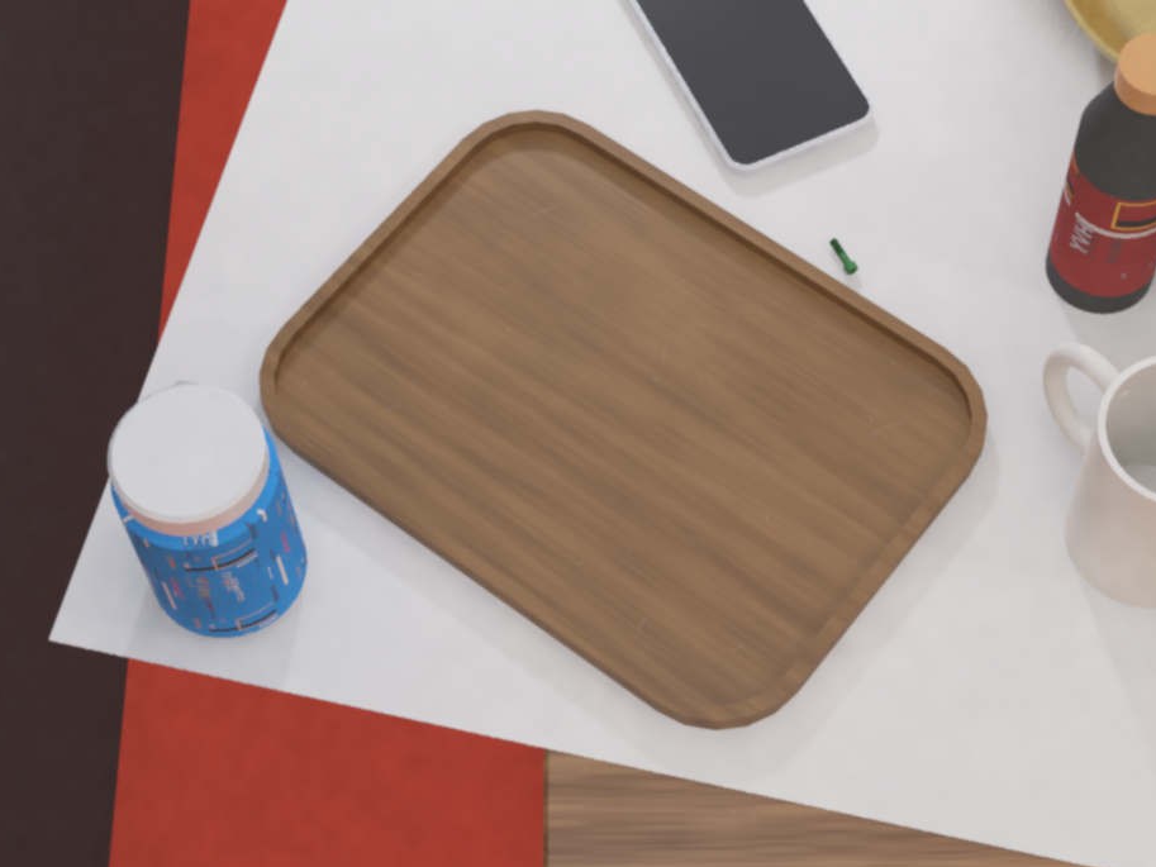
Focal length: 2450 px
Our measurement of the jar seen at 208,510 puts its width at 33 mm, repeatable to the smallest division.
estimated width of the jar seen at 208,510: 33 mm
